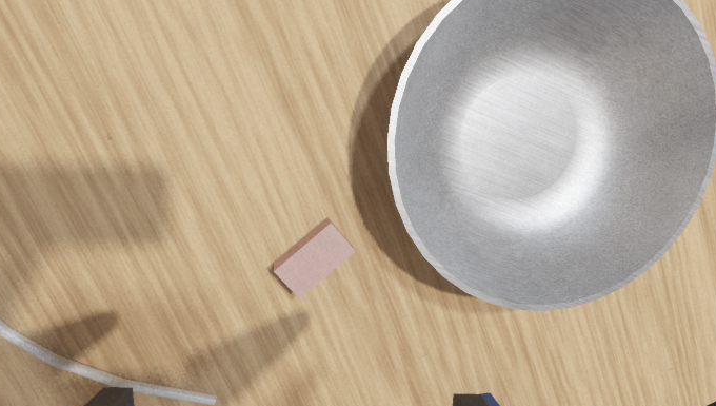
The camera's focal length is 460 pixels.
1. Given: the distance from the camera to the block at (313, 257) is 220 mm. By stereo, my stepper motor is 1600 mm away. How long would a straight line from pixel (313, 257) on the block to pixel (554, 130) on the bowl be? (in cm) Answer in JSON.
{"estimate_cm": 13.8}
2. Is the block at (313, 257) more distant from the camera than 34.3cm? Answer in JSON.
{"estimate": false}
